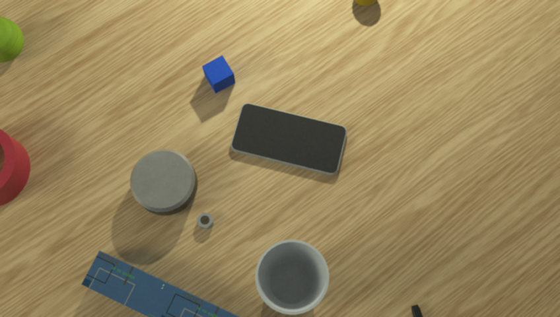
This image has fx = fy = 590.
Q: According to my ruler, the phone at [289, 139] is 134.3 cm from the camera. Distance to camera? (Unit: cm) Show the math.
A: Distance from the camera ≈ 134.3 cm (given)
No estimate is needed, so the answer is 134.3 cm.
